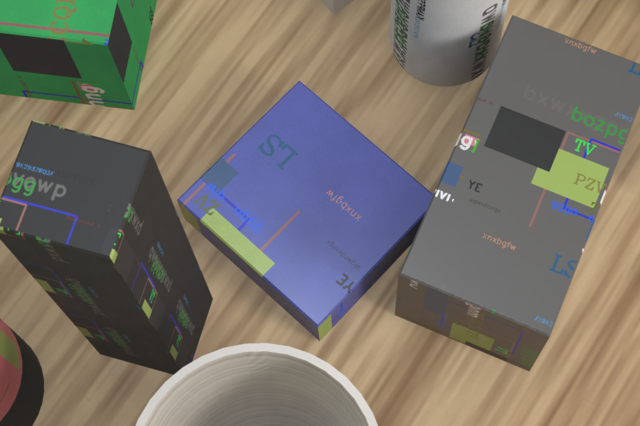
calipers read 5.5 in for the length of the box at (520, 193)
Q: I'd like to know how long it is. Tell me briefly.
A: From what you told me, 5.5 in.
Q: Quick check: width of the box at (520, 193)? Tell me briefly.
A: 2.5 in
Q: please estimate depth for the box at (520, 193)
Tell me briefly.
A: 21 in.
